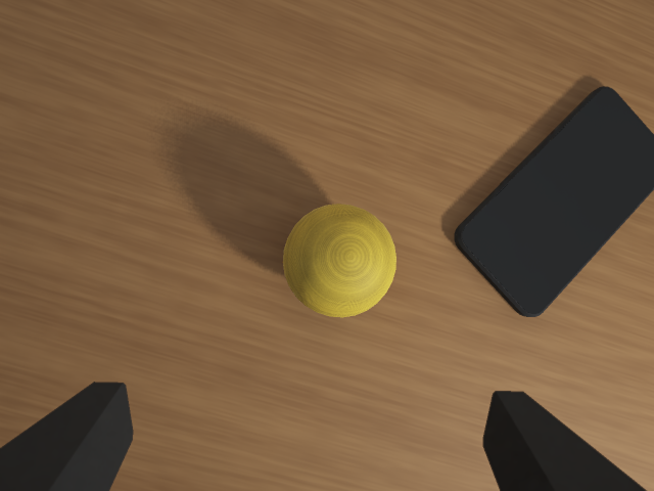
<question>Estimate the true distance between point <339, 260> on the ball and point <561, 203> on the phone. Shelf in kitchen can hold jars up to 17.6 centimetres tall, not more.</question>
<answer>15.7 centimetres.</answer>
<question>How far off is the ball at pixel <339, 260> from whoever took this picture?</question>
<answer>19.9 centimetres.</answer>
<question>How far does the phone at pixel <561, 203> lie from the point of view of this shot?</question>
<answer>27.1 centimetres.</answer>
